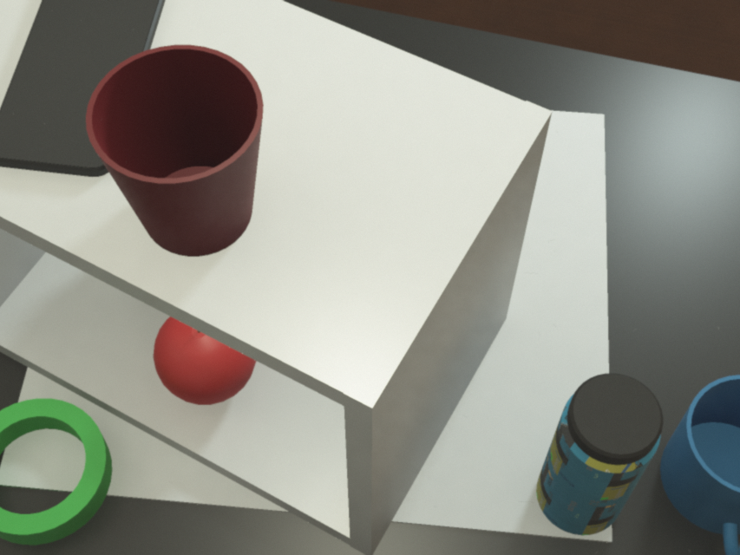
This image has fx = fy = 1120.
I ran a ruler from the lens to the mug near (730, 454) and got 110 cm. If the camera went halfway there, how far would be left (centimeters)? 55
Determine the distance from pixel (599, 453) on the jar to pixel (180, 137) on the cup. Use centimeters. 41.2
